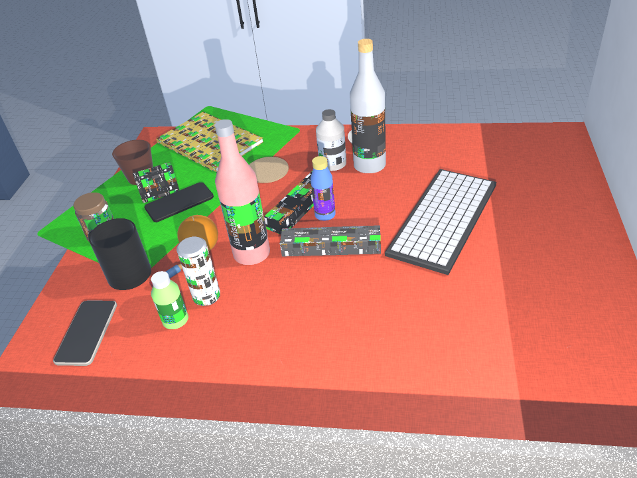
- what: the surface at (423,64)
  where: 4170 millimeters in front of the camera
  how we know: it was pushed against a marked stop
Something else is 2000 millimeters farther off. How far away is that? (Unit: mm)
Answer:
6170
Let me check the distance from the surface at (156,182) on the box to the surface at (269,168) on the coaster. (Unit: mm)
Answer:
340
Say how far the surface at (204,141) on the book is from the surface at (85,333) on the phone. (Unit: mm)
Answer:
808
